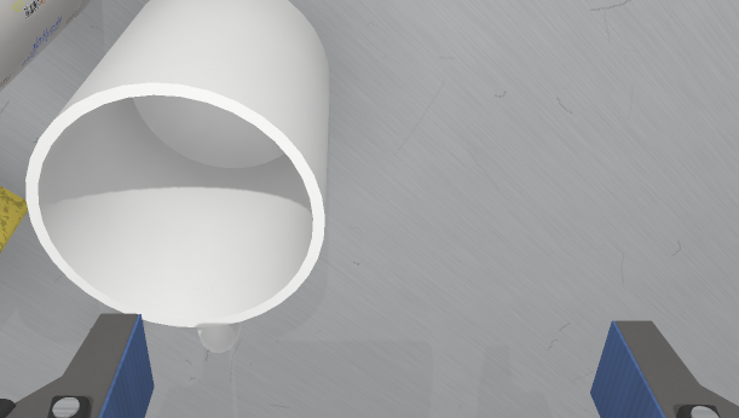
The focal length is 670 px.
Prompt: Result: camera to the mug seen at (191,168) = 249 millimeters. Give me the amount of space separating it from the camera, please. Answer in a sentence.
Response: It's 249 millimeters away.

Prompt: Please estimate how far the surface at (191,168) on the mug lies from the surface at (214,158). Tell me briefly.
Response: Straight line: 10 millimeters.

